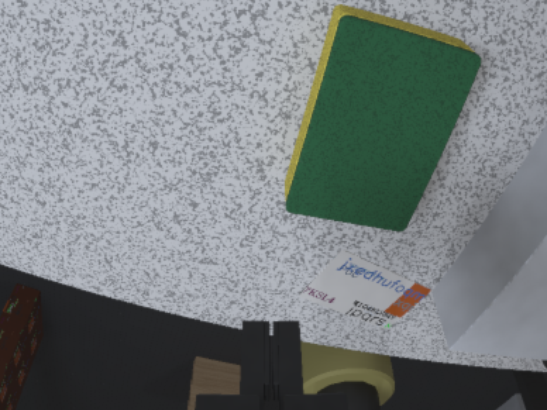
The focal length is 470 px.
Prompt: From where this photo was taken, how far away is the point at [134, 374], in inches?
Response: 82.6 inches

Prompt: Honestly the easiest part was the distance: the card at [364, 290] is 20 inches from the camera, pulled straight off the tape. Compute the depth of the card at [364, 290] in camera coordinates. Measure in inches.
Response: 20 inches

